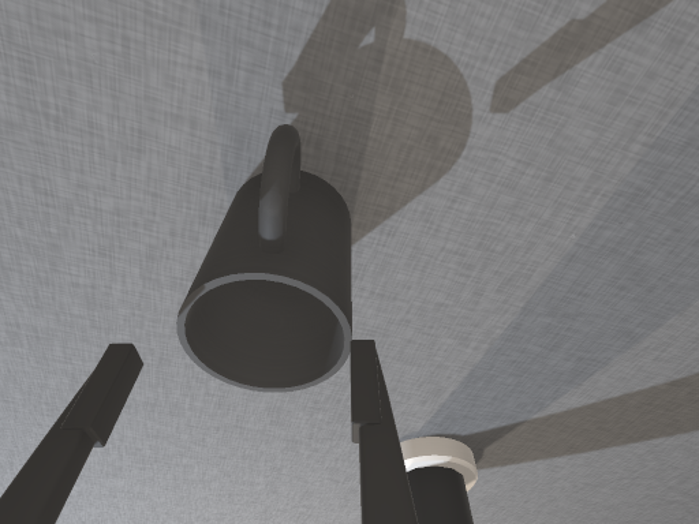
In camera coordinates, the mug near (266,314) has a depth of 210 mm.
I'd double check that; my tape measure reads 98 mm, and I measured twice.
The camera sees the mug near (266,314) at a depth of 98 mm.
